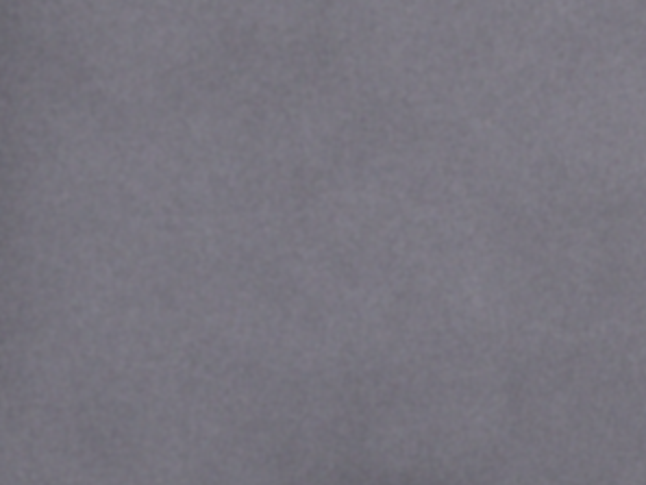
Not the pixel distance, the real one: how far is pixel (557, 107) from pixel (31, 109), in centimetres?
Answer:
about 5 centimetres
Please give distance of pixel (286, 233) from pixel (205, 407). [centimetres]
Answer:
about 1.8 centimetres
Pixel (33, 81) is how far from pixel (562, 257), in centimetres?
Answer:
about 5.3 centimetres
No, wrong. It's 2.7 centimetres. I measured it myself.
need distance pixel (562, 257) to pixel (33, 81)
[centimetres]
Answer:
2.7 centimetres
